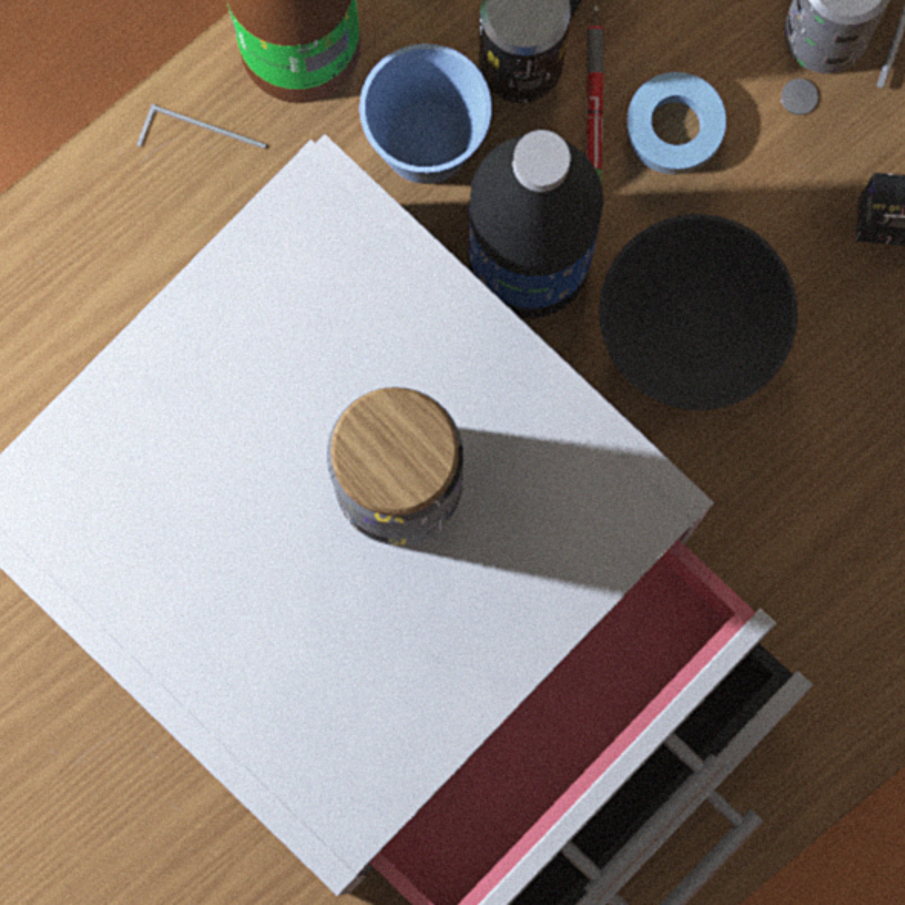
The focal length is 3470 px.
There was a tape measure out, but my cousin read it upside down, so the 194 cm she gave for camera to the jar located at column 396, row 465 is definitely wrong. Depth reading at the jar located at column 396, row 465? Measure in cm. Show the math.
Real size: about 6.8 cm
Edges: (329, 466), (462, 466)
Apparent size = 462 - 329 = 133 px
Distance = focal length * real size / apparent size = 3470 * 6.8 / 133 = 177.4 cm
